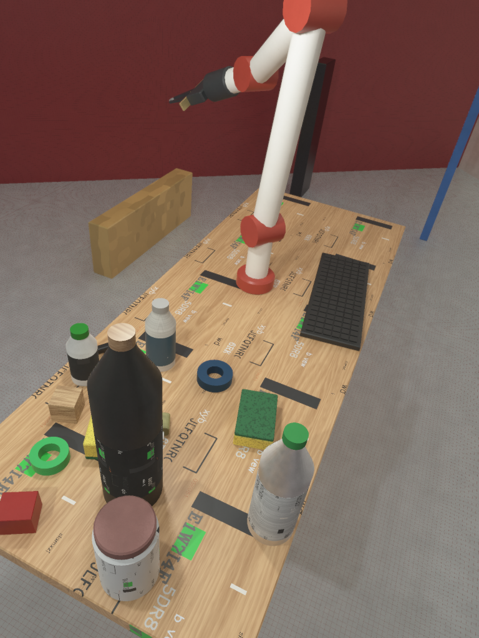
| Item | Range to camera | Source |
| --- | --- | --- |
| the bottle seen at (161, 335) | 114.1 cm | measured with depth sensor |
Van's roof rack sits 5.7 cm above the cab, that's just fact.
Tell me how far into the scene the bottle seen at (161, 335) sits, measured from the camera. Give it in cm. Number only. 114.1
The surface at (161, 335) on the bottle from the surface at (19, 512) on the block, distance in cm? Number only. 47.4
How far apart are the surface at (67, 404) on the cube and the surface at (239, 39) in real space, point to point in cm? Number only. 360.7
